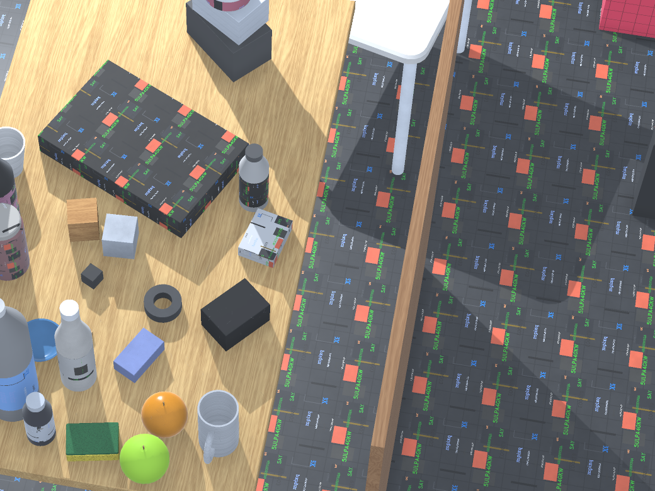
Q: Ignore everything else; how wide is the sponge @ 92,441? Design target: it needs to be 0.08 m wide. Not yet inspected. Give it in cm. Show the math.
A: Depth ~ 338.1 cm
Endpoints: (92, 423), (93, 460)
Size in the image = sqrt((93 - 92)**2 + (460 - 423)**2) = 37 px
Focal length ~ 2090 px
Physical size = depth * size in the image / focal length = 338.1 * 37 / 2090 = 6.0 cm
